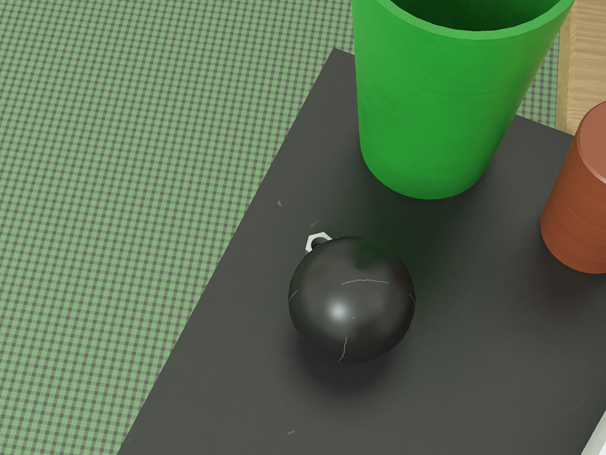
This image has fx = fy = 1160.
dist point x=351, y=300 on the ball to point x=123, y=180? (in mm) Somewhere around 792 millimeters.
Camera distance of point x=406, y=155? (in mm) Maybe 407 millimeters.
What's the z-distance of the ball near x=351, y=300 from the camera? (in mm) Maybe 370 millimeters.
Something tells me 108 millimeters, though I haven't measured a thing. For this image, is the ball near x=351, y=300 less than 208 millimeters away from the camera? No
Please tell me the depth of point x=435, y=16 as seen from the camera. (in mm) 422 millimeters or so.
